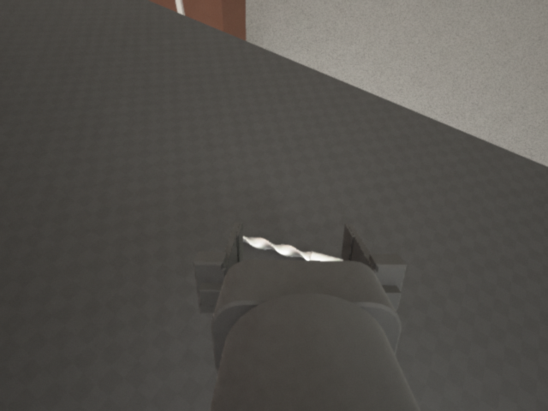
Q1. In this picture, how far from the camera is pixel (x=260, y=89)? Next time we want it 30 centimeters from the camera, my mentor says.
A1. 34.4 centimeters.

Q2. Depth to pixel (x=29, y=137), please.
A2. Close to 27.1 centimeters.

